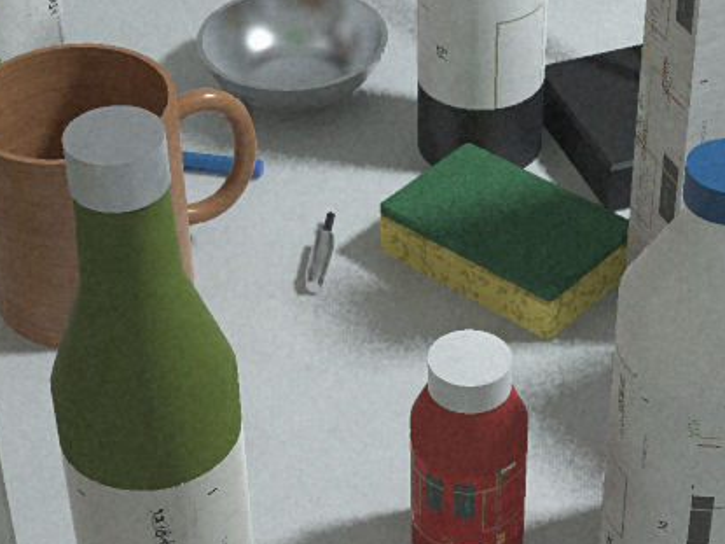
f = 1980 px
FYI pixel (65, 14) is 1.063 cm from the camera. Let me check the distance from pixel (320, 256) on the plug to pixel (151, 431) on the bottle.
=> 0.283 meters
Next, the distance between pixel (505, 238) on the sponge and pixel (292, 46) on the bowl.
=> 0.217 meters
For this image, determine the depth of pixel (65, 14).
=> It looks closer to 1.063 meters, so I'd double-check that 1.063 cm.
